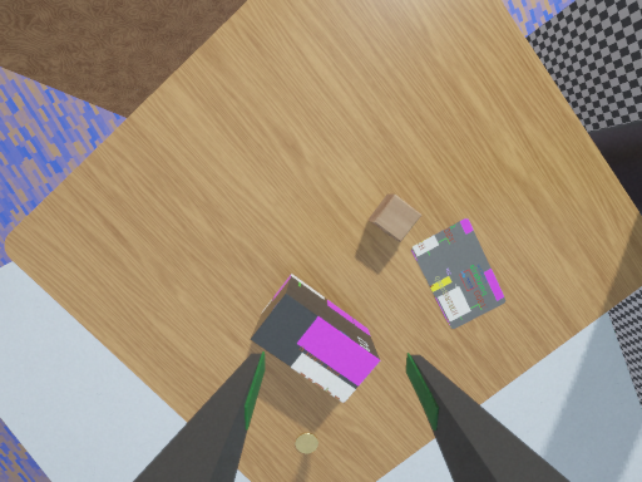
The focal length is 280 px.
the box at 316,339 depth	0.2 metres
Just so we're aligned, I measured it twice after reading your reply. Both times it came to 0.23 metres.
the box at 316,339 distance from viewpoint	0.23 metres
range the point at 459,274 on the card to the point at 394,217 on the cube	0.1 metres
